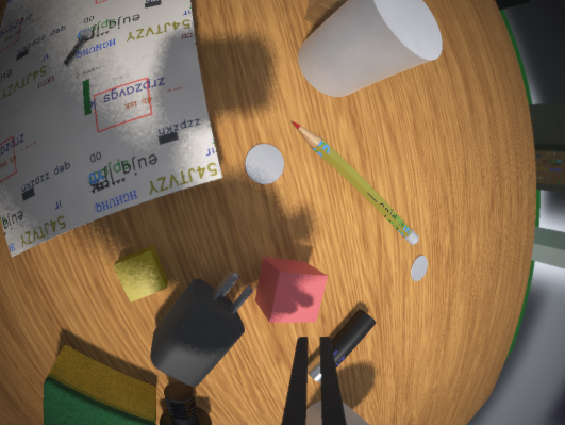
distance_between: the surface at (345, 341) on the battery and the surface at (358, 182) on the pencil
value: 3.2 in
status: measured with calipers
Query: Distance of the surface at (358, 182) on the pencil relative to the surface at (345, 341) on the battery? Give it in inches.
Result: 3.2 in.
